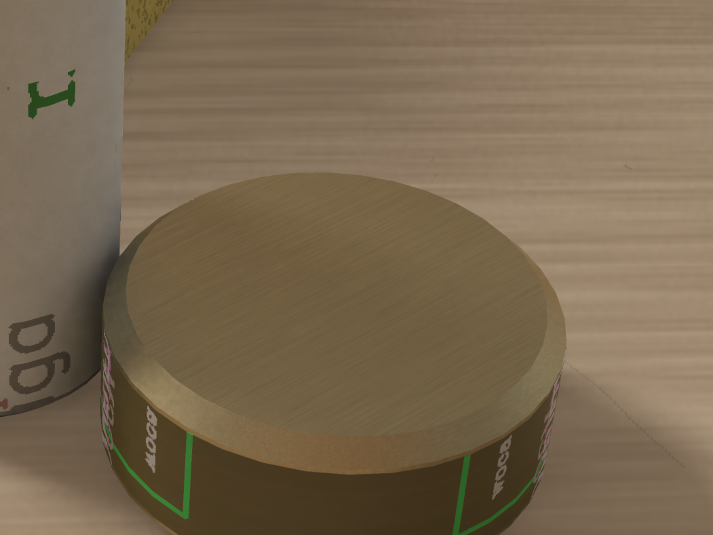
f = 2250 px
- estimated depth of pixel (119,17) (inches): 15.5
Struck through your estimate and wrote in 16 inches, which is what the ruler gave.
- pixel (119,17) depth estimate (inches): 16
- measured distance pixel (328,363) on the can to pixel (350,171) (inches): 4.7
